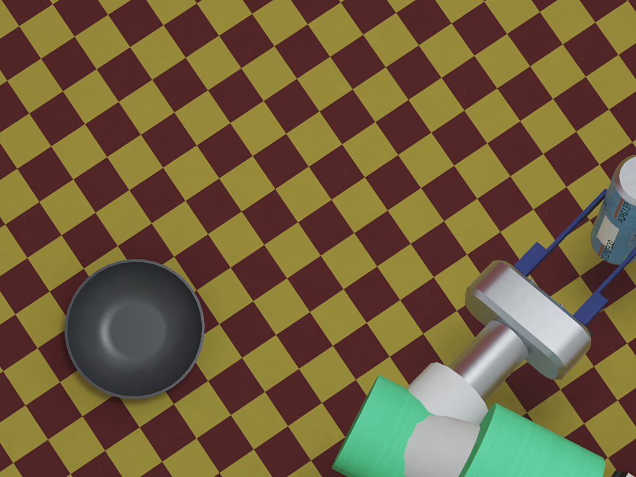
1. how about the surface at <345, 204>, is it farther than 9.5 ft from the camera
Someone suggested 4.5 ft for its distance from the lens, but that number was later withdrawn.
No.
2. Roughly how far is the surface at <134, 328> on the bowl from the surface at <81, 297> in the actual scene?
They're about 0.2 ft apart.
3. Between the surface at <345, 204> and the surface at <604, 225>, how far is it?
Close to 1.4 ft.
